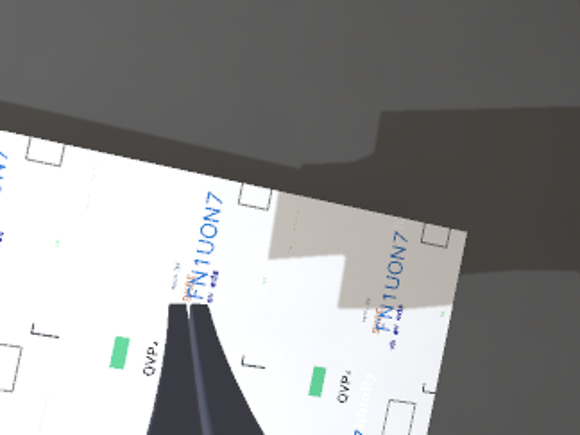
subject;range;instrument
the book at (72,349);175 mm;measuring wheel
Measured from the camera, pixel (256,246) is 194 mm away.
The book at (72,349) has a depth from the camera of 175 mm.
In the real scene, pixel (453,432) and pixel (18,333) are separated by 151 mm, point to point.
